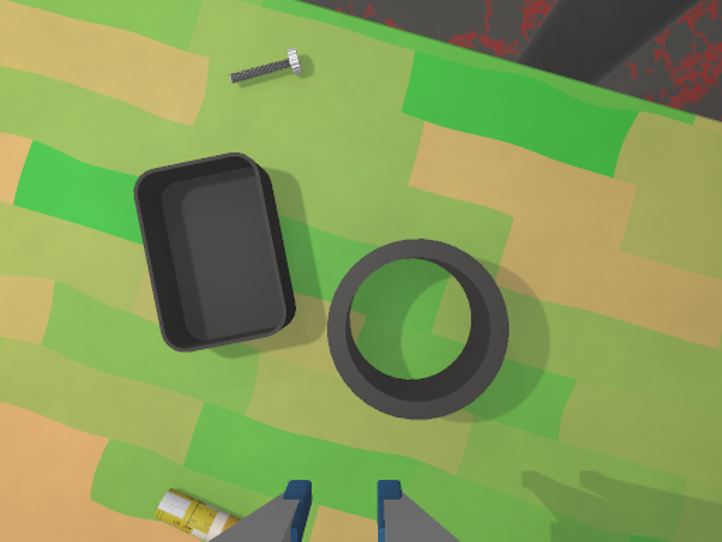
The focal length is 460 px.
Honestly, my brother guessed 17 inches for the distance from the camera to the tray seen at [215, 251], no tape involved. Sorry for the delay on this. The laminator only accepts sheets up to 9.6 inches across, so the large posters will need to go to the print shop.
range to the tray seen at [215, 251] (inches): 11.4
